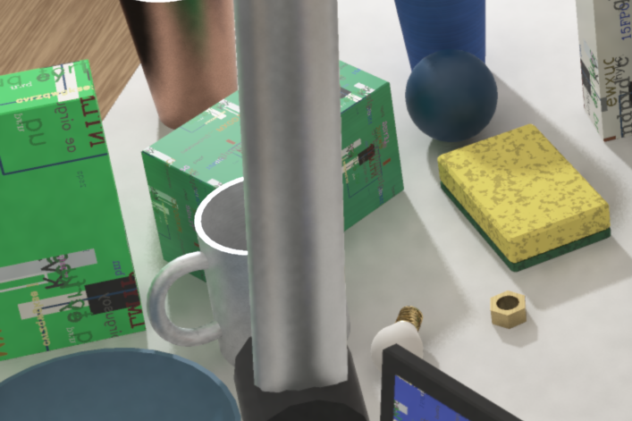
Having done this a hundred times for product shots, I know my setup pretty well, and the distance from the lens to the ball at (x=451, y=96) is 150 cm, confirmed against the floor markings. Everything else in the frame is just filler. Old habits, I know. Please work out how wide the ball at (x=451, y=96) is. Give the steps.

Distance = 150.0 cm (your figure)
Edges: (405, 95), (497, 95)
Size in pixels = 497 - 405 = 92 px
Focal length ≈ 2500 px
True size = distance * size in pixels / focal length = 150.0 * 92 / 2500 = 5.5 cm
